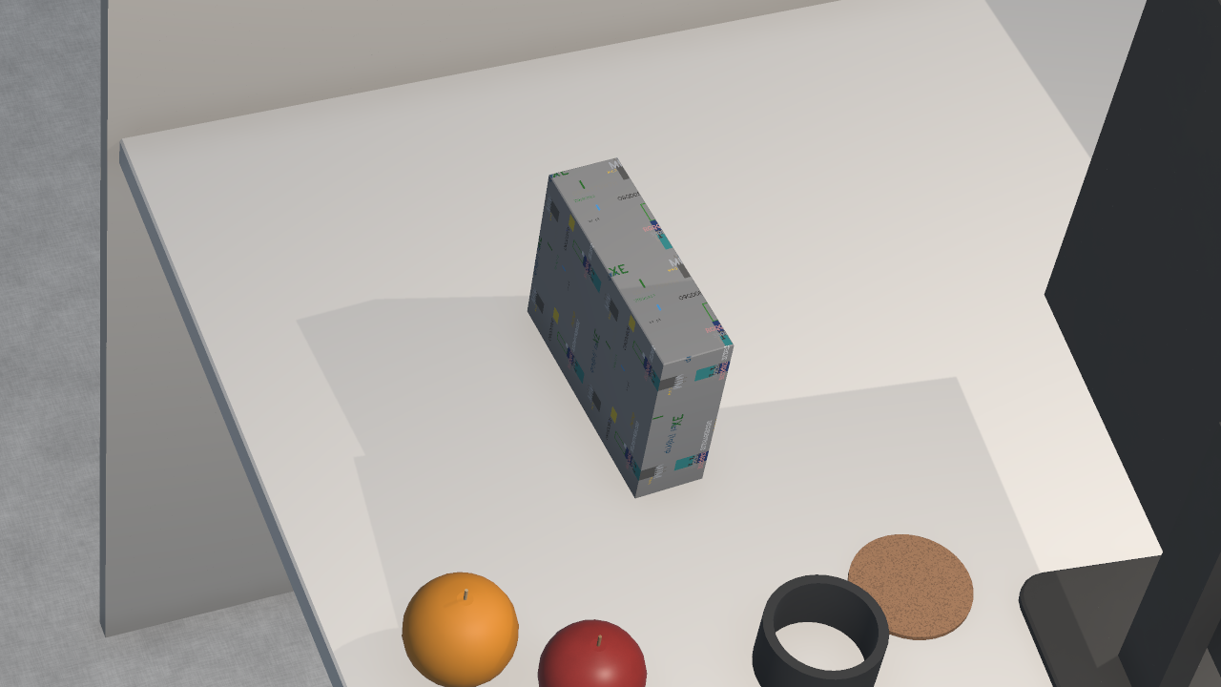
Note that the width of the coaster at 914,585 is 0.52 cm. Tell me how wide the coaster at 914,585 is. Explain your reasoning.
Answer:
0.52 cm can't be right, so I'll go by the picture.
Distance ~ 227.7 cm
Edge pixels: (879, 538), (951, 631)
Size in the image = sqrt((951 - 879)**2 + (631 - 538)**2) = 118 px
Focal length ~ 3080 px
Physical size = distance * size in the image / focal length = 227.7 * 118 / 3080 = 8.7 cm
